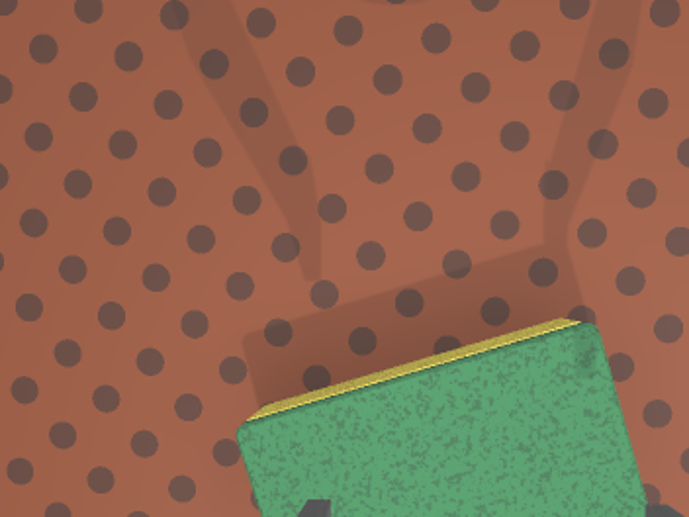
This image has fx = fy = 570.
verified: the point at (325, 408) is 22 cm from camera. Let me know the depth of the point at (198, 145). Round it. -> about 27 cm
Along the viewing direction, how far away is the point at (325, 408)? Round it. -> 22 cm
